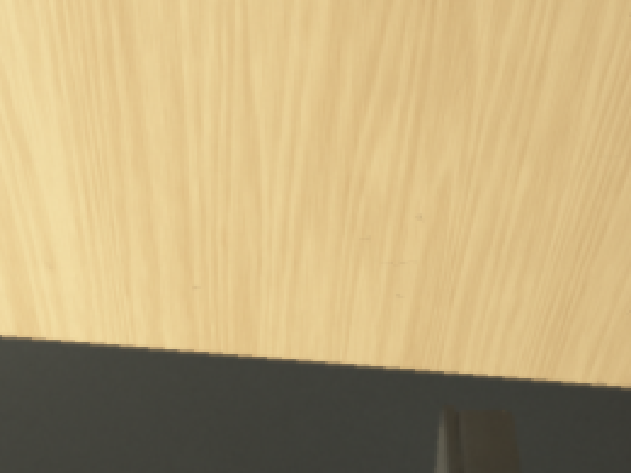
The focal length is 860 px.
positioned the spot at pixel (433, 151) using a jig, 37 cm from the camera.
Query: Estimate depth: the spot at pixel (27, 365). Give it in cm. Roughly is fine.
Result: 175 cm.
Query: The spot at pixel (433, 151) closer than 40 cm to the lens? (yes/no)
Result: Yes.
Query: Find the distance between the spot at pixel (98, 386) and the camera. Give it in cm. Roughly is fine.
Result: 177 cm.
